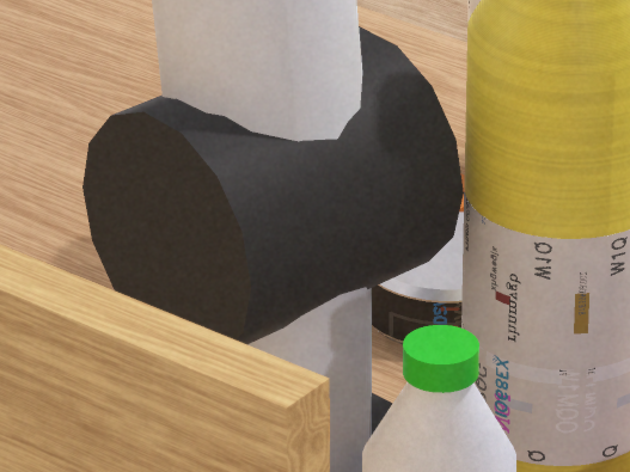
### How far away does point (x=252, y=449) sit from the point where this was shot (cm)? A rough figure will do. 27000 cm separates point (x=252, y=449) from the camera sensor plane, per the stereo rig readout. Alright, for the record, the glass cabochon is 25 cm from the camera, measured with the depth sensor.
That 27000 cm doesn't fit this picture. I'd estimate 104 cm.

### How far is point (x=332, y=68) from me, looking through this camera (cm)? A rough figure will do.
About 149 cm

